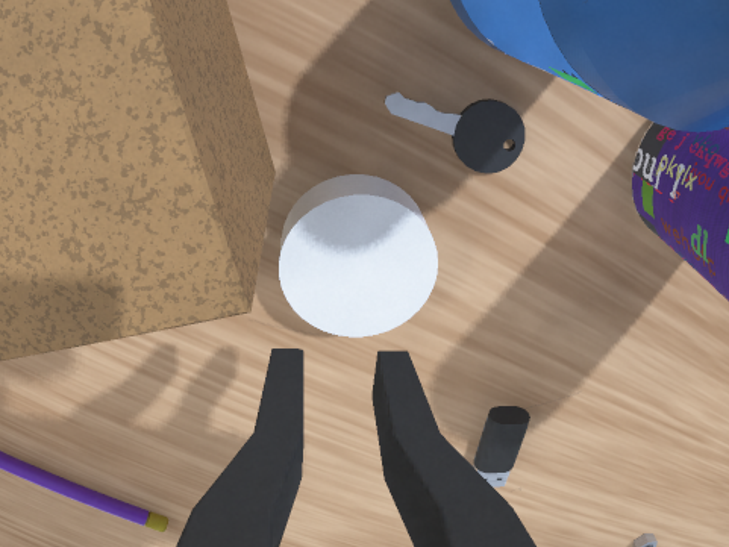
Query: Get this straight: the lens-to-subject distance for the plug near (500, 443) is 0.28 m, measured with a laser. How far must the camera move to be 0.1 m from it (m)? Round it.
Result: 0.18 m
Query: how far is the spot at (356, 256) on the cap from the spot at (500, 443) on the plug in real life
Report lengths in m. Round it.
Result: about 0.13 m
